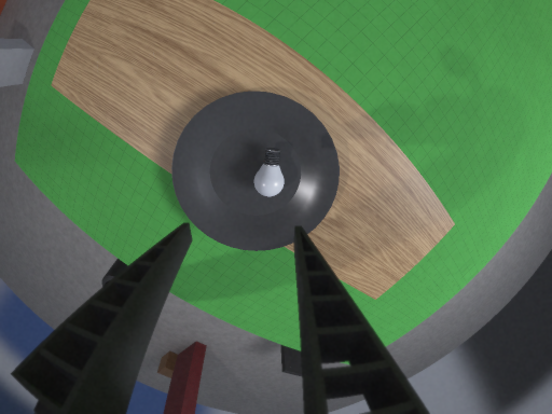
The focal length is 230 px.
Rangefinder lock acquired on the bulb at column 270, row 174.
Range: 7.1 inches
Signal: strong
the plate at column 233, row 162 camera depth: 7.8 inches
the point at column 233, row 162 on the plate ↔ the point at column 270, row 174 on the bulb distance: 1.6 inches
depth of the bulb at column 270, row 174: 7.1 inches
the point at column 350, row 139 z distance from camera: 7.6 inches
